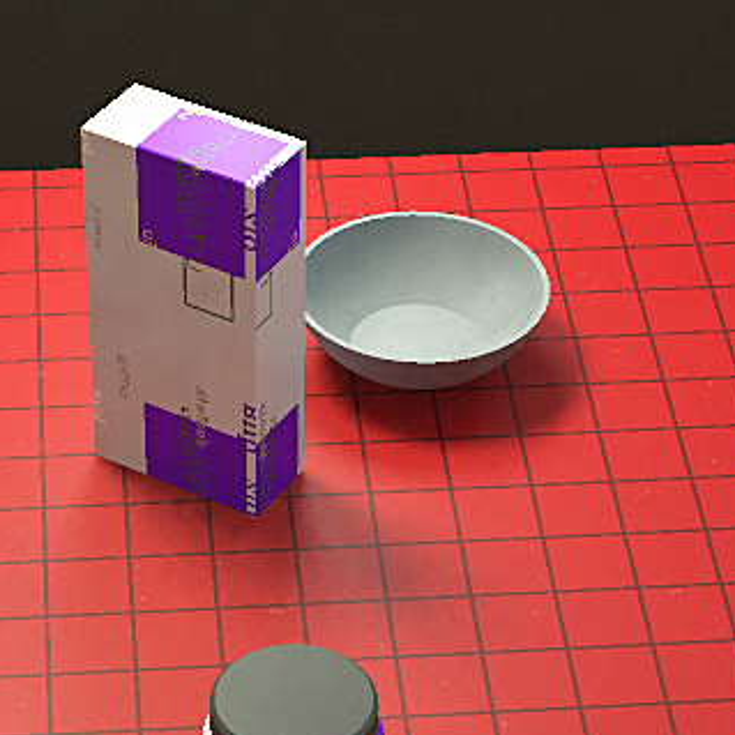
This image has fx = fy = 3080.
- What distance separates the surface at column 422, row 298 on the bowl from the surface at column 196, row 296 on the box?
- 0.7ft
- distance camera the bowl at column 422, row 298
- 5ft
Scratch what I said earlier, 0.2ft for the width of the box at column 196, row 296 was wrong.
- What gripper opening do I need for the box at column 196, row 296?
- 0.3ft
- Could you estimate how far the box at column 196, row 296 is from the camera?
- 4.4ft
